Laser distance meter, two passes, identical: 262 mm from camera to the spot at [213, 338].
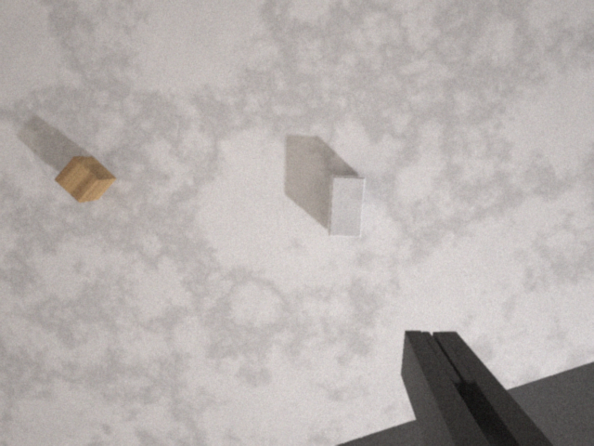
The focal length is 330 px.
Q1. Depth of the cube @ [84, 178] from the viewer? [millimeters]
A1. about 219 millimetres

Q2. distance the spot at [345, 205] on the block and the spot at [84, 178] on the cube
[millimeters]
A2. about 175 millimetres

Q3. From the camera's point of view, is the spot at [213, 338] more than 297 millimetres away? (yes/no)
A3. no

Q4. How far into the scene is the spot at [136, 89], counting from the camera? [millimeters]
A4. about 229 millimetres

